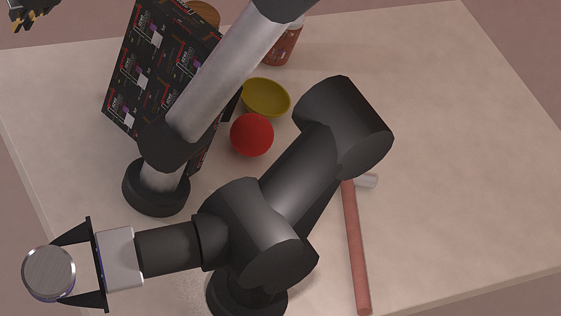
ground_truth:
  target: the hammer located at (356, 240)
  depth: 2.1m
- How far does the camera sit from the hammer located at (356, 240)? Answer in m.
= 2.1
